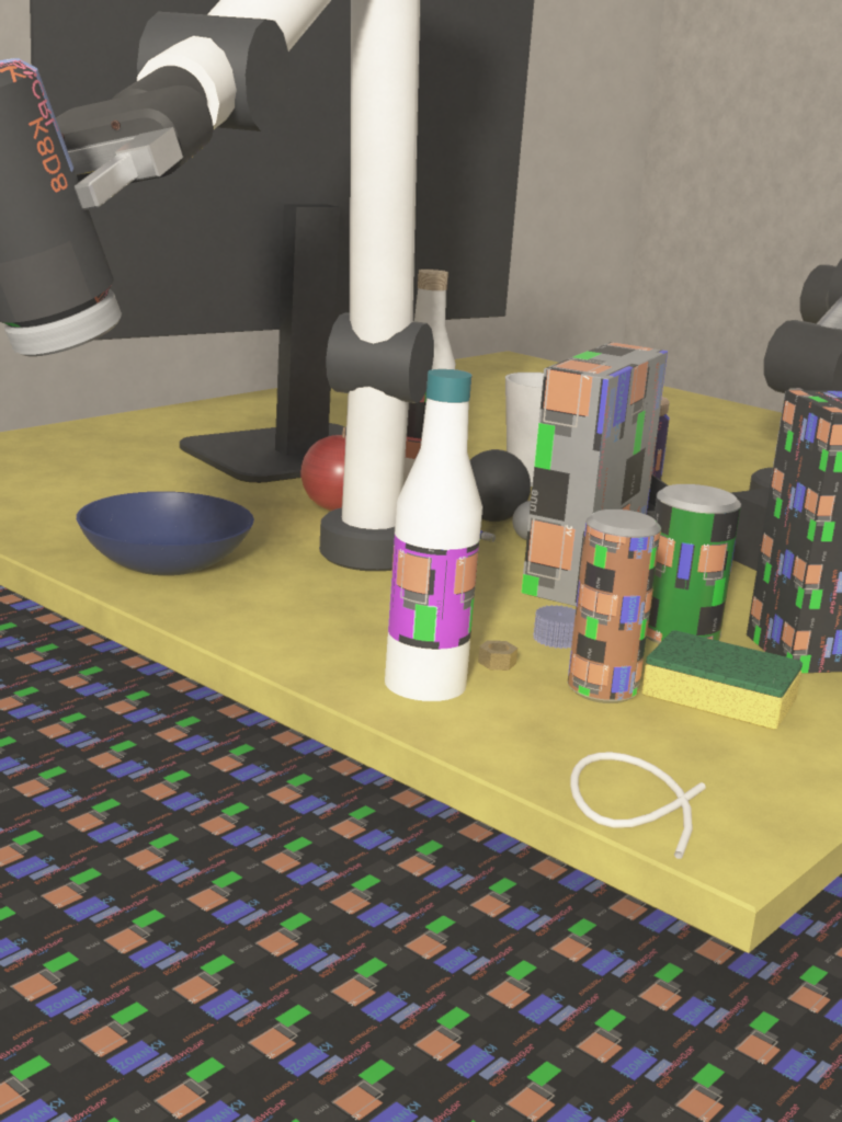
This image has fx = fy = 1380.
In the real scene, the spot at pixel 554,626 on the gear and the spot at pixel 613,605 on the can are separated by 12.2 centimetres, point to point.
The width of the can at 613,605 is 5.2 centimetres.
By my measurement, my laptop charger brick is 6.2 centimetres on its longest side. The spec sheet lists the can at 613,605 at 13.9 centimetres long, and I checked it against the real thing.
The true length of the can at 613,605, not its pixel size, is 13.9 centimetres.
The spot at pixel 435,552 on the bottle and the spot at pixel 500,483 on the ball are 41.4 centimetres apart.
